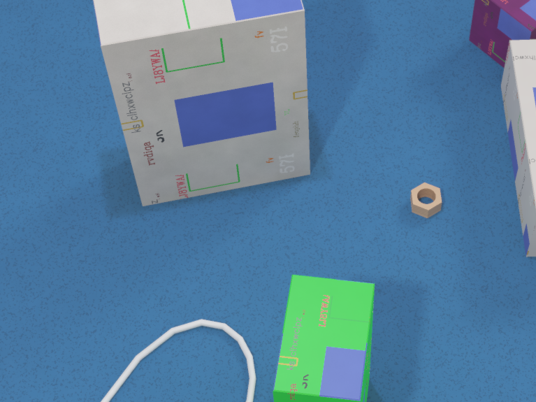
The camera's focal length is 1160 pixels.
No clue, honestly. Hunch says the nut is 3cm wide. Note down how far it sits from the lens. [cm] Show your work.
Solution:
Actual span ≈ 2.6 cm
Edge pixels: (411, 202), (440, 198)
Span in pixels = √((440 - 411)² + (202 - 198)²) = 29 px
Distance = focal length × actual span / span in pixels = 1160 × 2.6 / 29 = 104.0 cm
